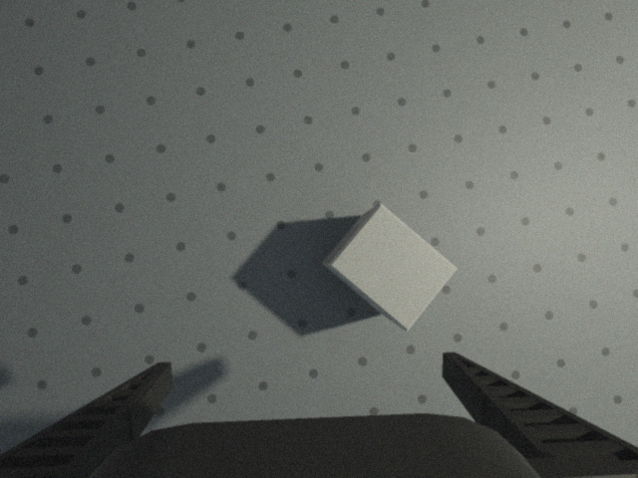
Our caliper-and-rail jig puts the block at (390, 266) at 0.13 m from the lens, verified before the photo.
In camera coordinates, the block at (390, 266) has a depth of 0.13 m.
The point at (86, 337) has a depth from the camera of 0.16 m.
